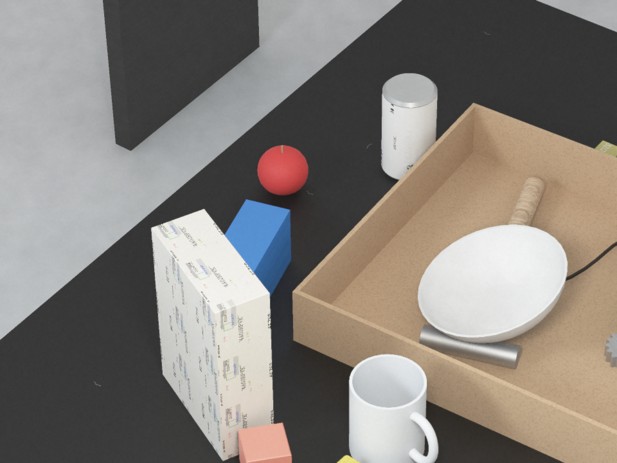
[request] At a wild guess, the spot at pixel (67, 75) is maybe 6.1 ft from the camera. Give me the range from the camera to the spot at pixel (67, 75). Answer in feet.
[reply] 14.2
